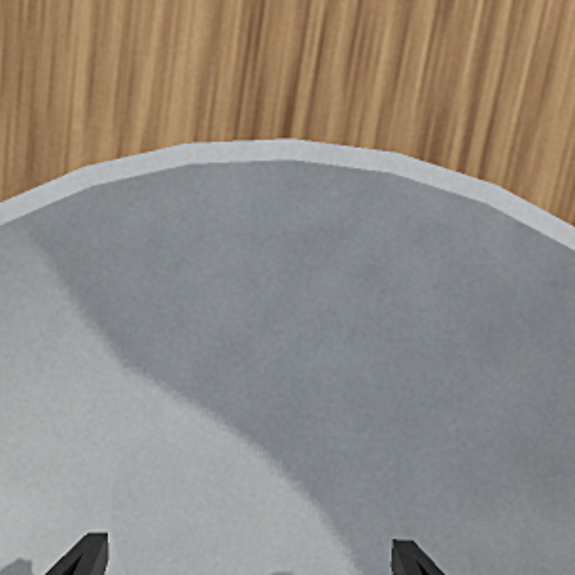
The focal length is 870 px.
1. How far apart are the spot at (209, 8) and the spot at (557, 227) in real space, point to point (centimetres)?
8.3
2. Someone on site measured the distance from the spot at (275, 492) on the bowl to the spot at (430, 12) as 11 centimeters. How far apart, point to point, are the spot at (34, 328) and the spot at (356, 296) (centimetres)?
6.6
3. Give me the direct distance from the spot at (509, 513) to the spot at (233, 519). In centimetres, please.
6.3
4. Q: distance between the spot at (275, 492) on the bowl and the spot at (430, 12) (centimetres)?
11
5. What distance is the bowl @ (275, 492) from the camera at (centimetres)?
20.1
